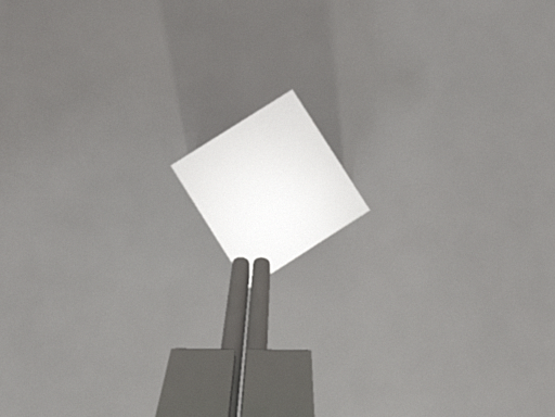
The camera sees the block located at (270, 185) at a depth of 188 millimeters.
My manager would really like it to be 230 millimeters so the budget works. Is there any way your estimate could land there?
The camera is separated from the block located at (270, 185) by 188 millimeters.
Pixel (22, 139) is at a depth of 243 millimeters.
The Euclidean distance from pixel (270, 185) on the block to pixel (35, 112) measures 135 millimeters.
